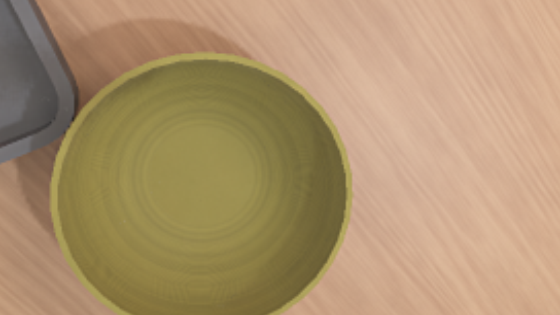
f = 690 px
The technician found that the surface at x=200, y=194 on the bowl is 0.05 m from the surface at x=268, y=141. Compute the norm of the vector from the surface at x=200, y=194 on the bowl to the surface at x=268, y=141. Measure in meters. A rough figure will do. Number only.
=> 0.05
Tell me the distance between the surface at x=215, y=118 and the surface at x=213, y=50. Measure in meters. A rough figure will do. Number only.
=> 0.04
